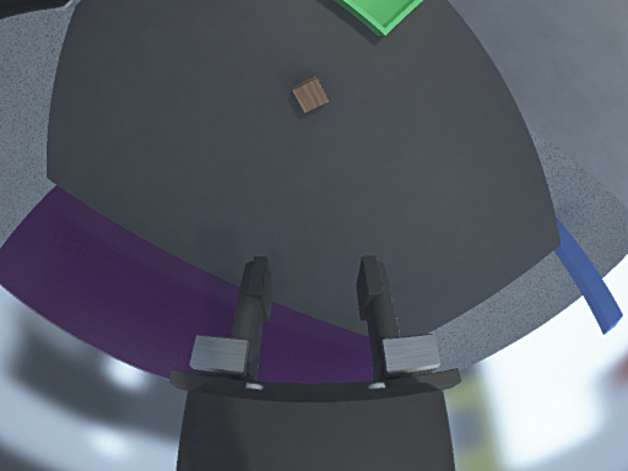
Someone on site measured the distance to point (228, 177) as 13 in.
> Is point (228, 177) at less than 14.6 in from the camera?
Yep.
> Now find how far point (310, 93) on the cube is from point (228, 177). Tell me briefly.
Straight line: 6.4 in.
